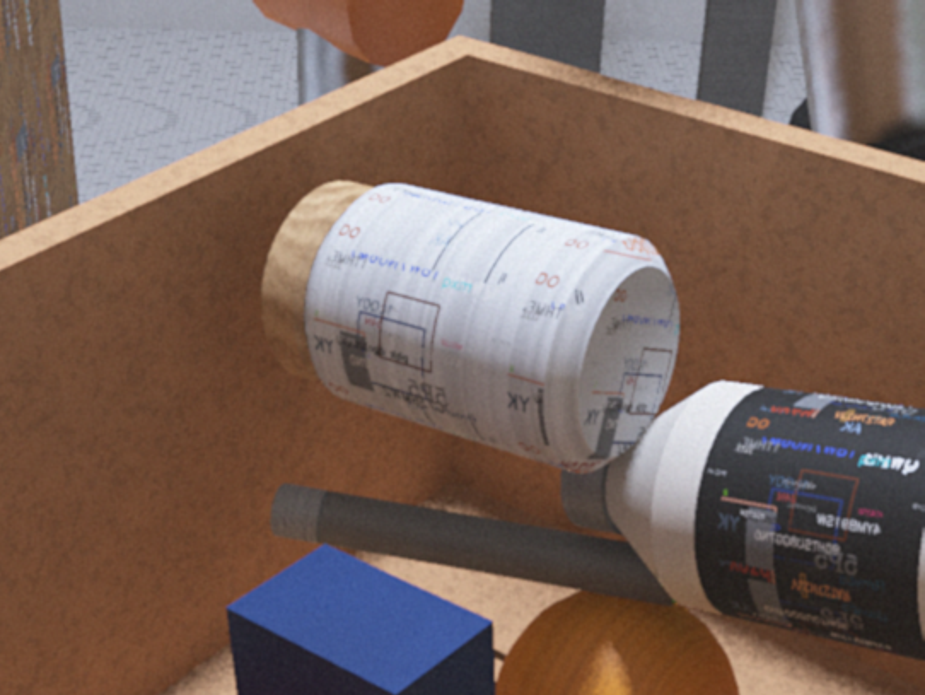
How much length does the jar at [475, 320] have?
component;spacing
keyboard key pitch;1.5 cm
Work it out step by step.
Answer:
Distance ≈ 45.4 cm
Edge pixels: (272, 249), (669, 375)
Span in pixels = sqrt((669 - 272)^2 + (375 - 249)^2) = 417 px
Focal length ≈ 1730 px
Actual span = distance * span in pixels / focal length = 45.4 * 417 / 1730 = 10.9 cm
